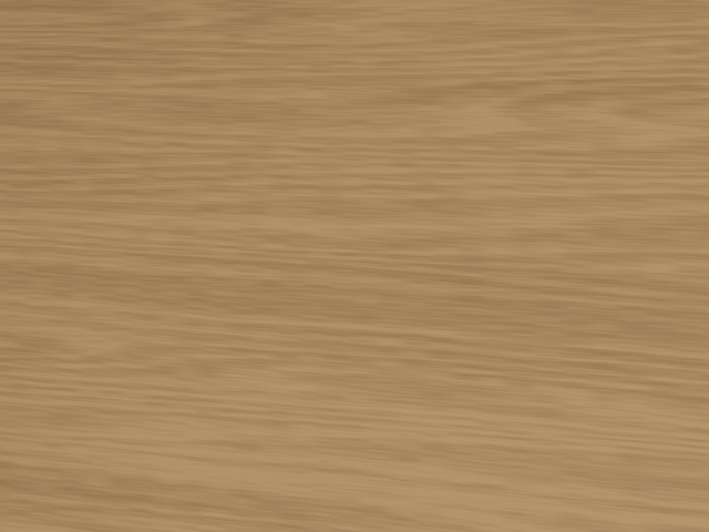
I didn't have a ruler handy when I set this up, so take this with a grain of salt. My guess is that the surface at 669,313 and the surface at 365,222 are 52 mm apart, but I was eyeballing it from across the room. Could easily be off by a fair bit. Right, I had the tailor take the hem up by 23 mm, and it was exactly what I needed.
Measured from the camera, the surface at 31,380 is 179 mm away.
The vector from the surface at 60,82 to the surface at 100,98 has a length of 13 mm.
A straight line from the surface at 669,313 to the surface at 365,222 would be 68 mm long.
